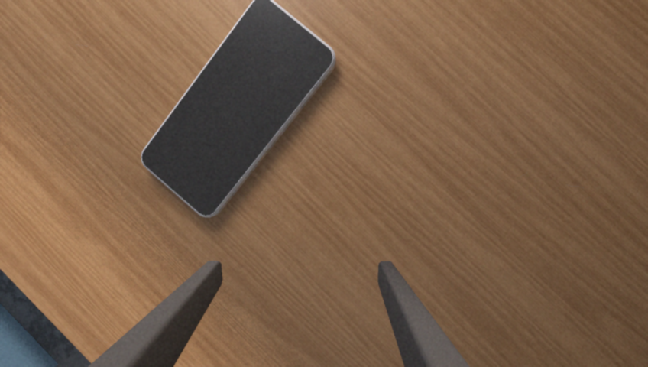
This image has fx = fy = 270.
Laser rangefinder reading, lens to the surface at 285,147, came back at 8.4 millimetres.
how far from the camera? 8.4 millimetres can't be right. It looks like about 206 millimetres.
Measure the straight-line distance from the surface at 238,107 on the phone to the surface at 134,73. 94 millimetres
